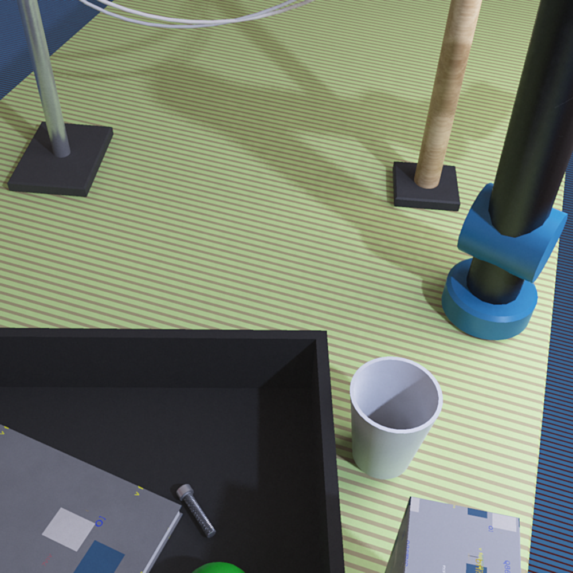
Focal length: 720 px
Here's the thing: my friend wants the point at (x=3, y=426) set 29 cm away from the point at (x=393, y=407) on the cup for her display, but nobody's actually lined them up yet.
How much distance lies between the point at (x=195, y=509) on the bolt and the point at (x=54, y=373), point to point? 18.2 cm
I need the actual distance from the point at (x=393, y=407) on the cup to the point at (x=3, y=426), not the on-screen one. 33.3 cm
